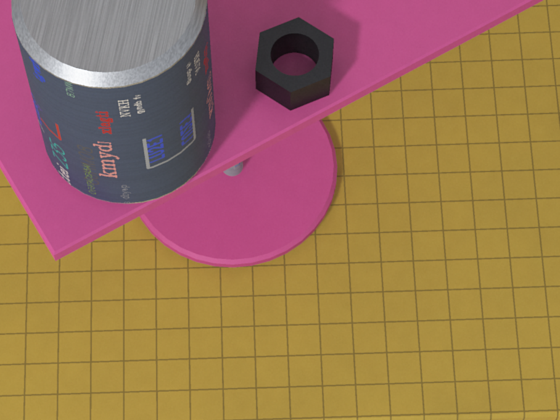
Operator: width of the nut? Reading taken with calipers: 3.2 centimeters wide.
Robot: 3.2 centimeters.
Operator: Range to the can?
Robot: Roughly 68.7 centimeters.
